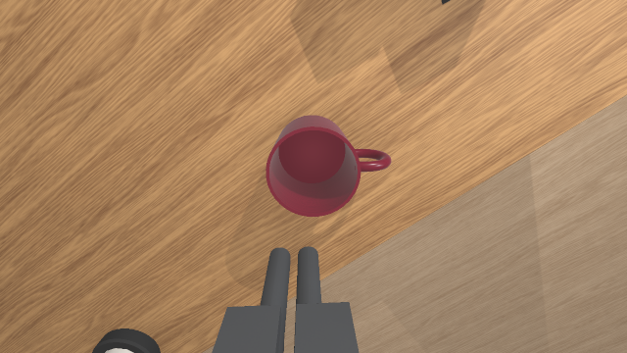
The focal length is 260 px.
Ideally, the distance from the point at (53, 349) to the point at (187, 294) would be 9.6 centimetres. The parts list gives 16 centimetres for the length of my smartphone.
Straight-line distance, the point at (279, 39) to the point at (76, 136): 25.3 centimetres.
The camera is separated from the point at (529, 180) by 111.9 centimetres.
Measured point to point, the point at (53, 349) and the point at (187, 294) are 24.3 centimetres apart.
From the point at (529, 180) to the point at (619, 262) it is 70 centimetres.
